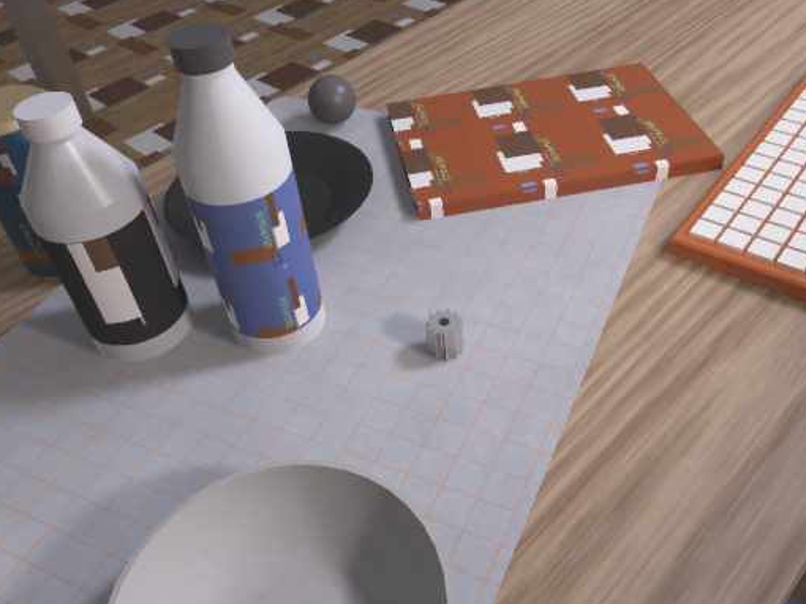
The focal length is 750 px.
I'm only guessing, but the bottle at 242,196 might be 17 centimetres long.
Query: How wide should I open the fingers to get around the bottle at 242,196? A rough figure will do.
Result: It measures about 6 centimetres.
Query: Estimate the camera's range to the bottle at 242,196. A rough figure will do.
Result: Around 39 centimetres.
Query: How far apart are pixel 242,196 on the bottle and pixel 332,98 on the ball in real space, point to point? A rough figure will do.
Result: The distance is about 28 centimetres.
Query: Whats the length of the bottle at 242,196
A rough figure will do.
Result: About 19 centimetres, I think.
